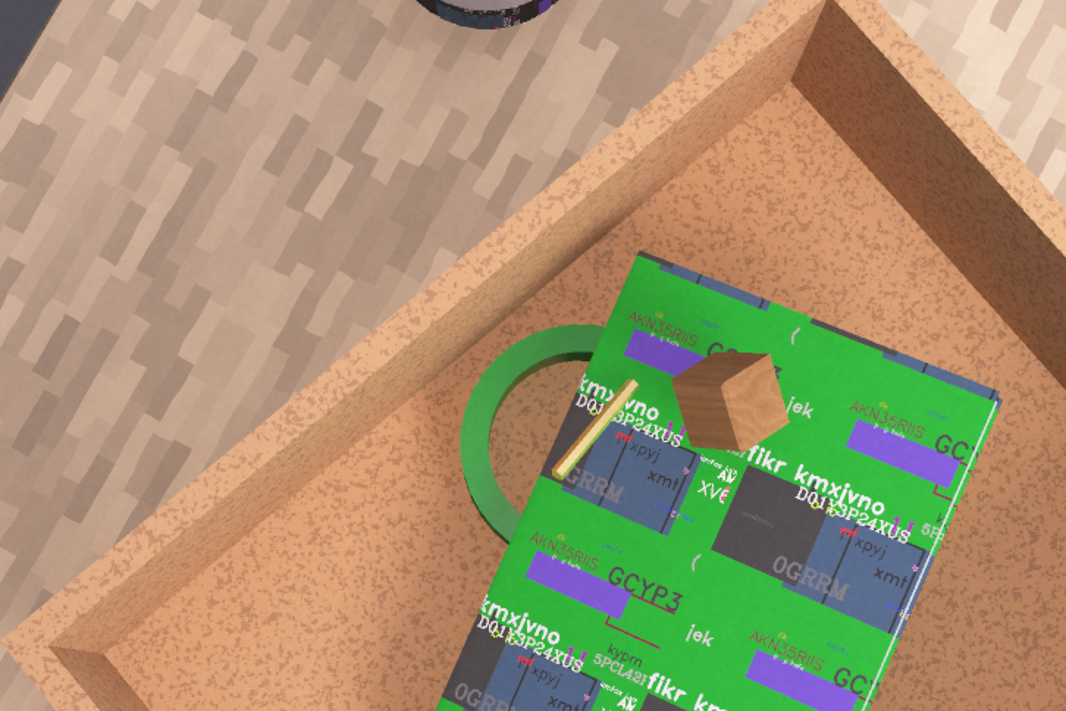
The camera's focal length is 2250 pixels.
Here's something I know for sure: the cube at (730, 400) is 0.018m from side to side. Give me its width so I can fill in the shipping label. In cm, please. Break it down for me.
Actual span ≈ 1.8 cm, as given
There's nothing to calculate: the width is 1.8 cm.
